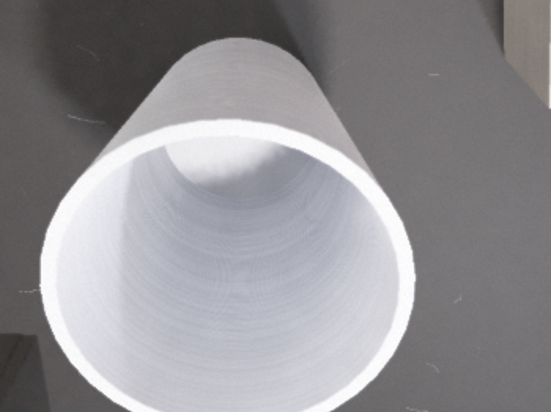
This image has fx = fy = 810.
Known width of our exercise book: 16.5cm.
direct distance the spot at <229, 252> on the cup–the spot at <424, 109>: 7.6cm
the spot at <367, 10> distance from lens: 24.2cm
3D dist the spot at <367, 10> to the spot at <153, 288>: 10.3cm
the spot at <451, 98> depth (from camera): 25.4cm
